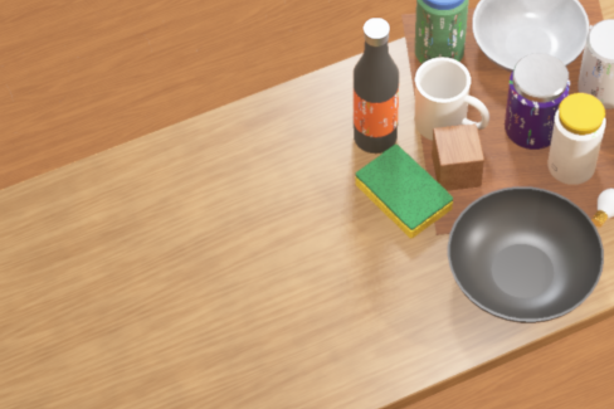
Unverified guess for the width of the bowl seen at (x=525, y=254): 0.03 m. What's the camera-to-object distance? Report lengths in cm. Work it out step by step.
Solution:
Physical span: about 19.7 cm
Edges: (448, 254), (603, 254)
Span in the image = 603 - 448 = 155 px
Focal length: about 1650 px
Distance = focal length * physical span / span in the image = 1650 * 19.7 / 155 = 209.7 cm
